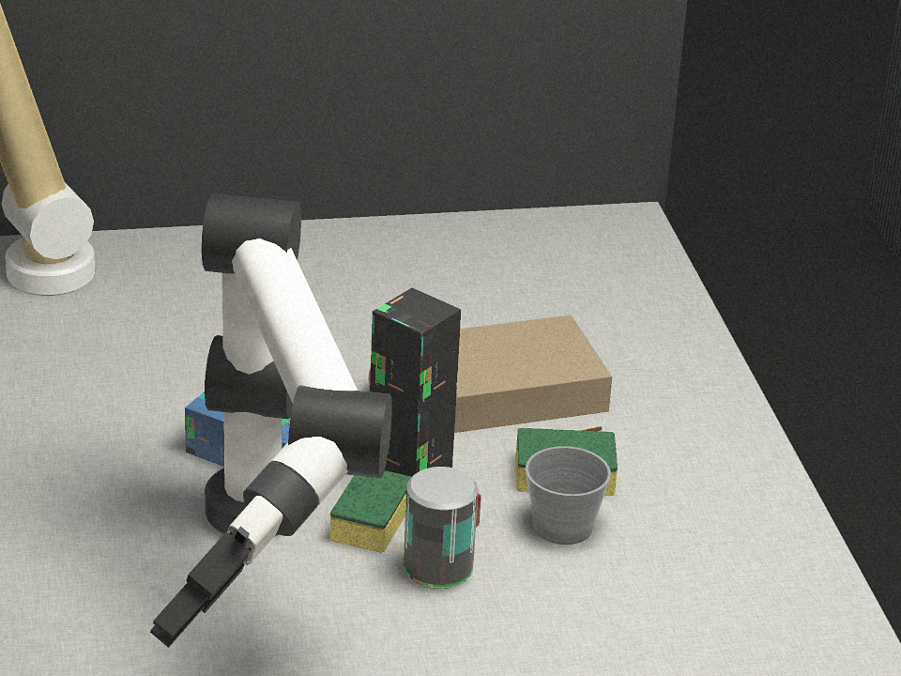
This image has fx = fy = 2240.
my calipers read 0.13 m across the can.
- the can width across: 0.13 m
